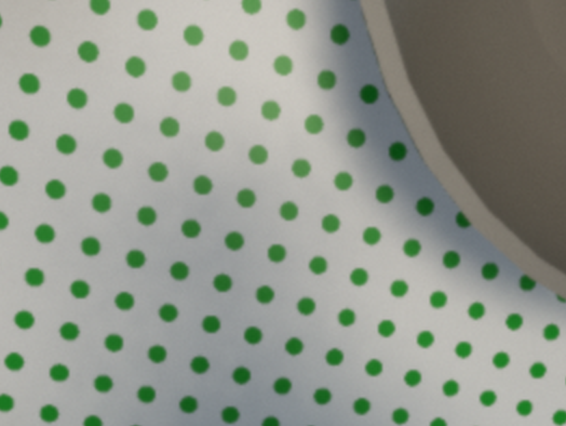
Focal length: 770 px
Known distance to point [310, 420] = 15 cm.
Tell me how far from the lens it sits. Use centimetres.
Based on your figure, 15 cm.
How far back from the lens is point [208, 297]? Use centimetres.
Depth: 14.8 cm.
